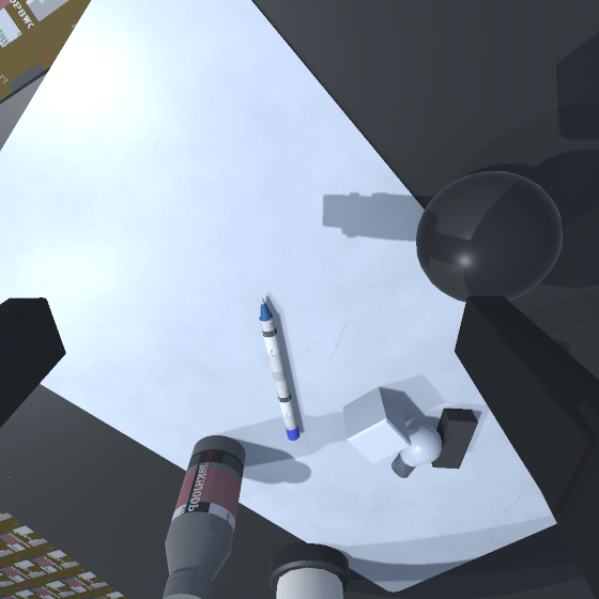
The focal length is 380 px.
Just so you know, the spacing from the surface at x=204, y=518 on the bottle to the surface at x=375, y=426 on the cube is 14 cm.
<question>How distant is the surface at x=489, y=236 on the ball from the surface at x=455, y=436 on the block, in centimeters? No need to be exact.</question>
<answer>20</answer>
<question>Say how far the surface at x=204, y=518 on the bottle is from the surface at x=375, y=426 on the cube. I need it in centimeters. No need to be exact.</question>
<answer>14</answer>
